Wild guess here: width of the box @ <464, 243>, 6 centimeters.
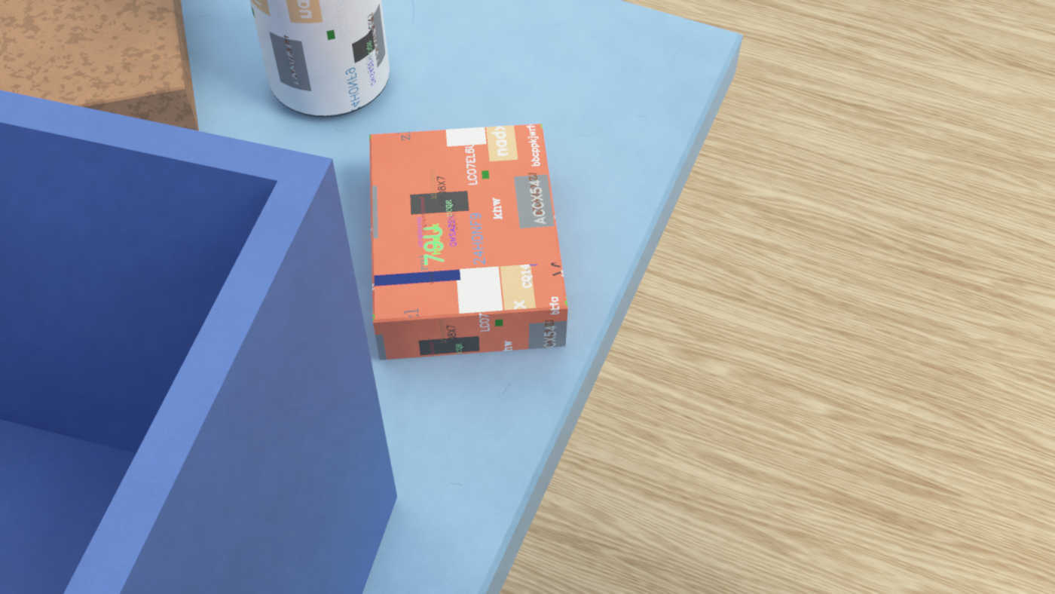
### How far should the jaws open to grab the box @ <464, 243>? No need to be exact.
approx. 7 centimeters

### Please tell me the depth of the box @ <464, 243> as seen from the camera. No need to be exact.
approx. 42 centimeters

